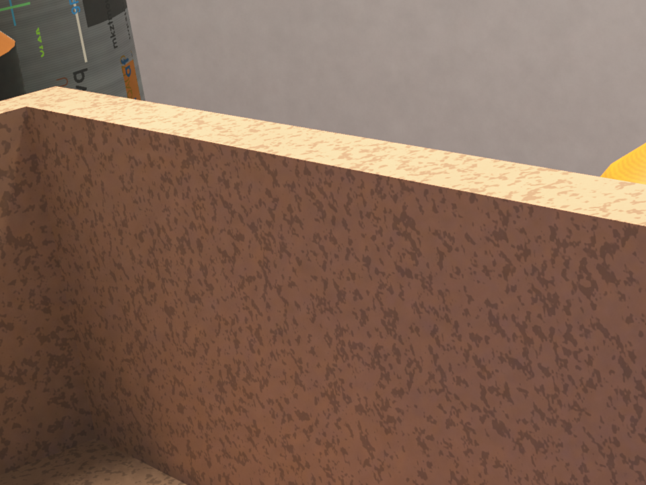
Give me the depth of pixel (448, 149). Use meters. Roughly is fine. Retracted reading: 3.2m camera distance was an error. approx. 3.81m
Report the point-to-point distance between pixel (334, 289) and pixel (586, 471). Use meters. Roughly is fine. approx. 0.06m
